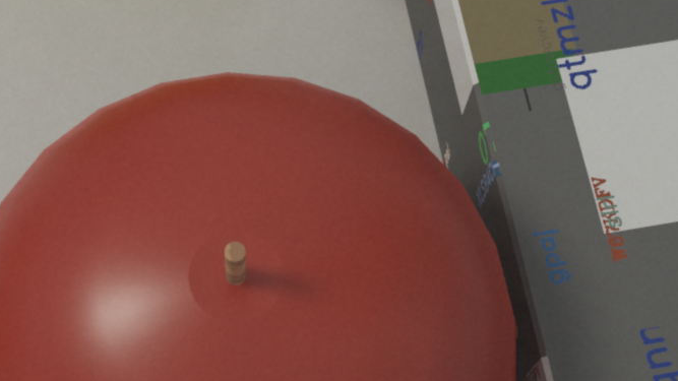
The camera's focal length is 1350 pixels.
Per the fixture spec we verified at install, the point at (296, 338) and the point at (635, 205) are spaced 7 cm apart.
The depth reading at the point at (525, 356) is 21 cm.
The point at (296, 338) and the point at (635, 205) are 7 cm apart.
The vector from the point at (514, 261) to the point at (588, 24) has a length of 4 cm.
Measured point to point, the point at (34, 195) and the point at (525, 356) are 8 cm apart.
